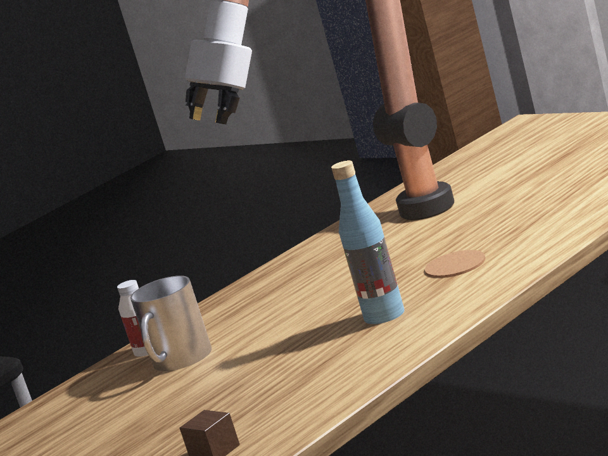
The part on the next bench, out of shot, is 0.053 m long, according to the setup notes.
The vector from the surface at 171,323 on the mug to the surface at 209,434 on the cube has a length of 0.34 m.
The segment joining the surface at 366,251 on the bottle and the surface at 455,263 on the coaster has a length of 0.22 m.
